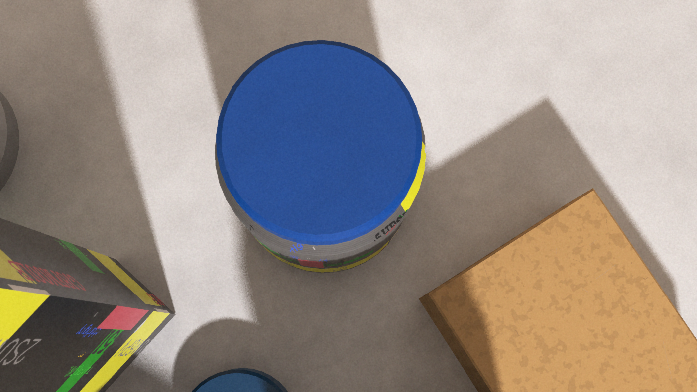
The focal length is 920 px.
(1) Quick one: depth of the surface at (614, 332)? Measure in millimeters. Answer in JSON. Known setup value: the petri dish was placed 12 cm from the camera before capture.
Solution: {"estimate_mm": 339}
